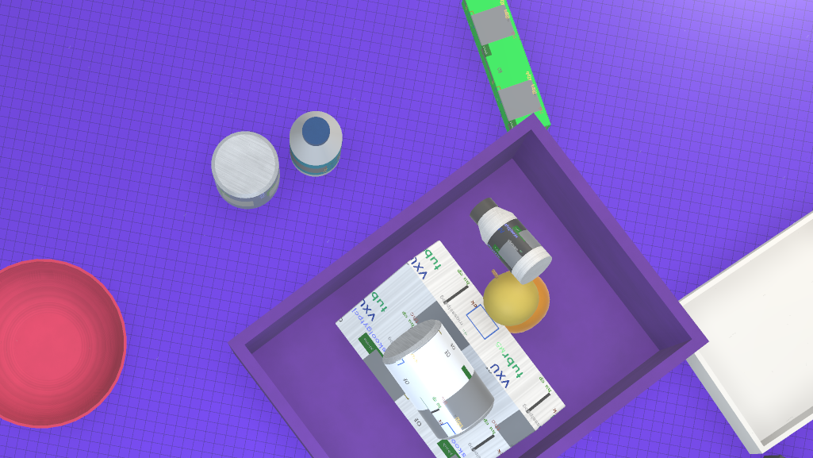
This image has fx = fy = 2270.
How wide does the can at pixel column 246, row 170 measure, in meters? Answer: 0.07 m.
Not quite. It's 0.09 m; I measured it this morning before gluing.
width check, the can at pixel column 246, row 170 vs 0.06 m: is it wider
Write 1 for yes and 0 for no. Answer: 1
